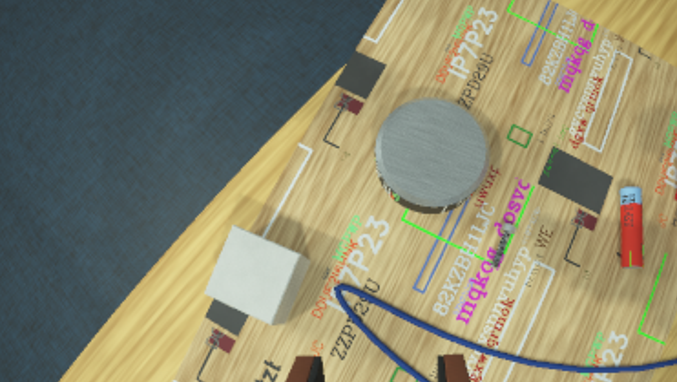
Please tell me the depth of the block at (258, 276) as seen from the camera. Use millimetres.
340 mm.
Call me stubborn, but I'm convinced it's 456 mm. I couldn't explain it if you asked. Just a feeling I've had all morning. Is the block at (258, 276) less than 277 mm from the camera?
No.
